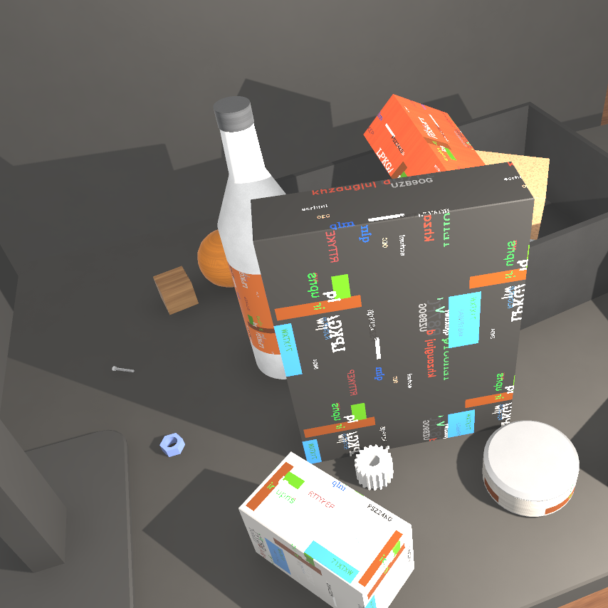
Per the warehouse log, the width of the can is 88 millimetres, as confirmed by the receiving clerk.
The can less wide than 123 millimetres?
yes
